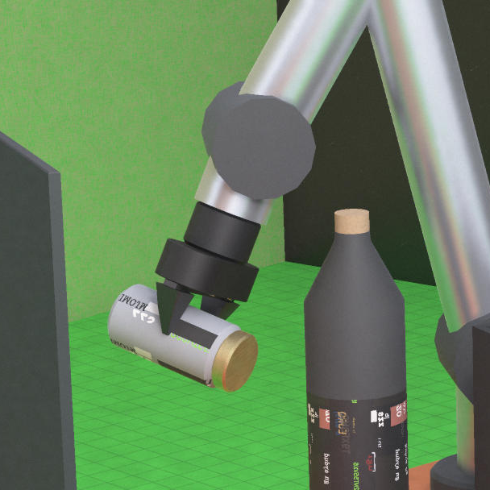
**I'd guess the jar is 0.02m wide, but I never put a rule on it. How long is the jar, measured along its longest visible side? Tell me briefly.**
About 0.14m, I think.

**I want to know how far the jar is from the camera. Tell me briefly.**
2.52m from the camera.

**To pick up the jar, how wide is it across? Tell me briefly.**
Maybe 0.06m.

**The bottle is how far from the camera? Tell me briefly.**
About 2.43m from the camera.

